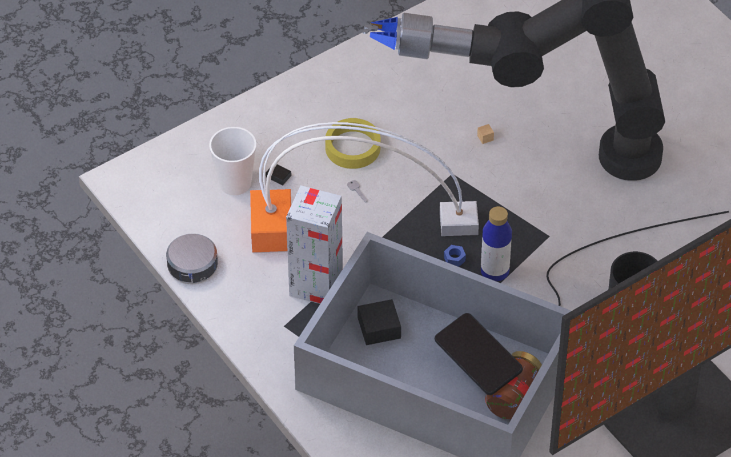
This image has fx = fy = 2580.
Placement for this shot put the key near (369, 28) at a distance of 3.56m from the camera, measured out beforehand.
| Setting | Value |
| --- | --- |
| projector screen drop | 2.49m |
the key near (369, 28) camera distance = 3.56m
